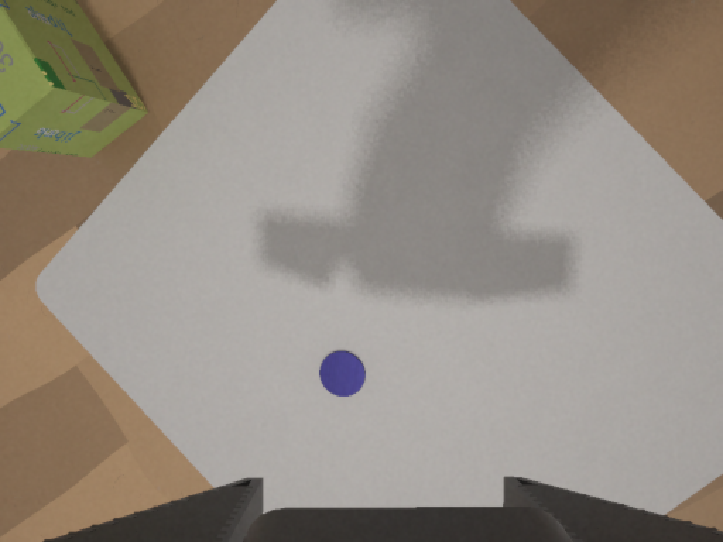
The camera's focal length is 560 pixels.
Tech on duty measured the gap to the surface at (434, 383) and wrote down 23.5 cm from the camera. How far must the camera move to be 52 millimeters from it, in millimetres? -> 183 millimeters.
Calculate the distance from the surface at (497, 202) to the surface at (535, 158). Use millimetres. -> Approximately 22 millimeters.
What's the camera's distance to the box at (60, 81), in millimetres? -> Approximately 190 millimeters.
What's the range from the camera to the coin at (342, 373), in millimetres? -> Approximately 240 millimeters.
